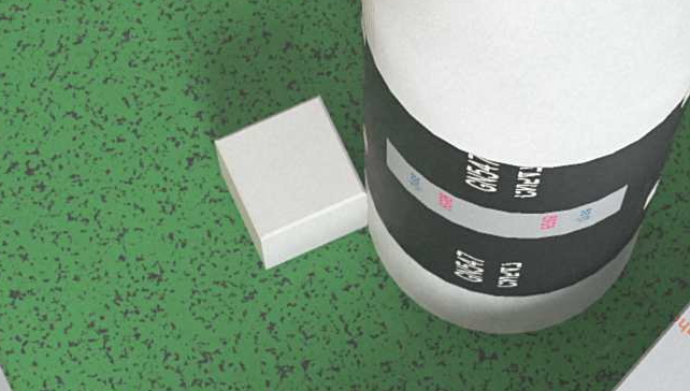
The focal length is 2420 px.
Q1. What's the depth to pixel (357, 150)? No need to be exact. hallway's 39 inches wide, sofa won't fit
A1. 26 inches

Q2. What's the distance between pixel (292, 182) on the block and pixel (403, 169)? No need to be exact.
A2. 3 inches

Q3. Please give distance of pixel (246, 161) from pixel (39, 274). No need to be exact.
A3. 3 inches

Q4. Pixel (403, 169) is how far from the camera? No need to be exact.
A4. 22 inches

